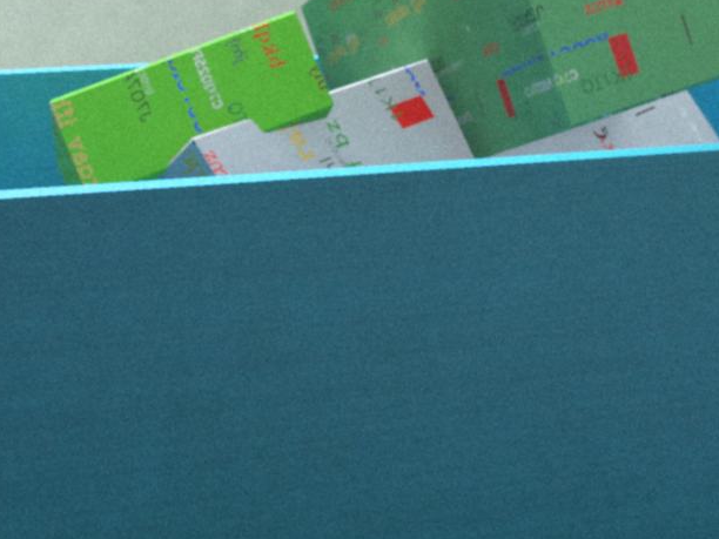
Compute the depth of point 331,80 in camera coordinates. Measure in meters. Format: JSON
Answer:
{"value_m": 0.631}
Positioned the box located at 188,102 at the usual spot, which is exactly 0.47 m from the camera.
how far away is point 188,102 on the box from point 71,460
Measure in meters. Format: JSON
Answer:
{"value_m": 0.125}
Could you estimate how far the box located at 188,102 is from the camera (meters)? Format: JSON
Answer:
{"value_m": 0.47}
